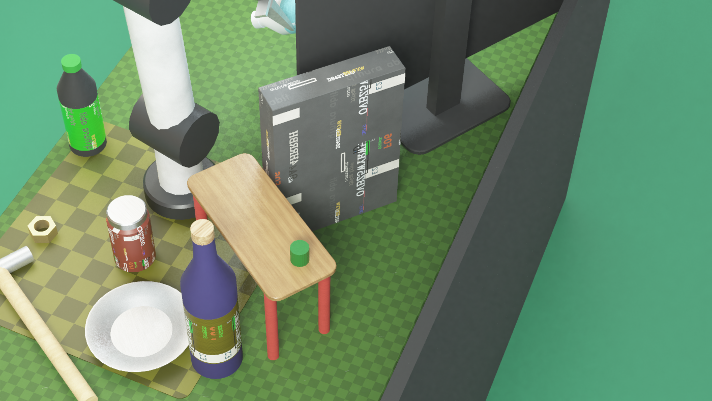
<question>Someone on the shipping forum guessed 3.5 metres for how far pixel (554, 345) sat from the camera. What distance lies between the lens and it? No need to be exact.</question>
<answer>around 2.6 metres</answer>
